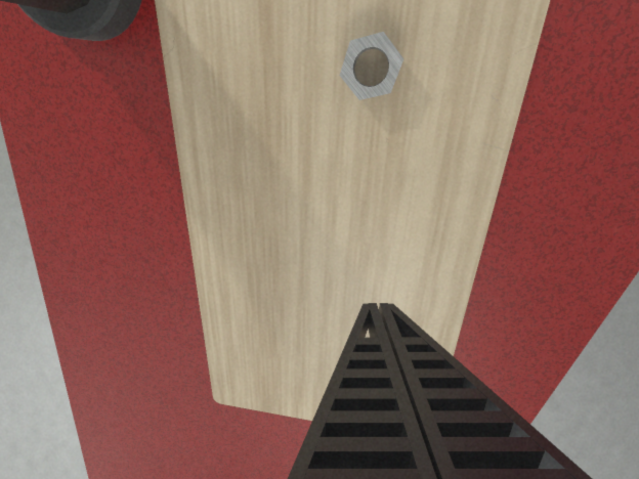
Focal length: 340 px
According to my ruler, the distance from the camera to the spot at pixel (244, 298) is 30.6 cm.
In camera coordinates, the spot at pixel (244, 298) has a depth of 30.6 cm.
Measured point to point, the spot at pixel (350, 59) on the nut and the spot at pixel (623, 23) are 14.6 cm apart.
